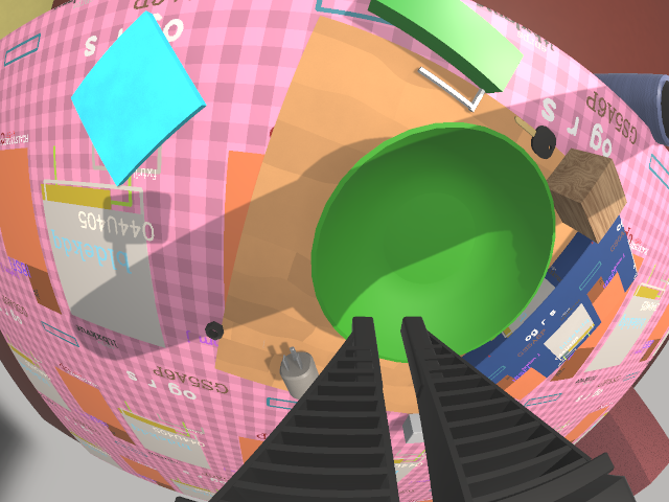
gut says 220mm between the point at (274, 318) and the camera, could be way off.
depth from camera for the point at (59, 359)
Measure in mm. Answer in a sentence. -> The point at (59, 359) sits about 305mm away.
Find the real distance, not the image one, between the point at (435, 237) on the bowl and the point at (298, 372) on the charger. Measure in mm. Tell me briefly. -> Roughly 165mm in a straight line.
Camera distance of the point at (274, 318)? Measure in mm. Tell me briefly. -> Estimated at 247mm.
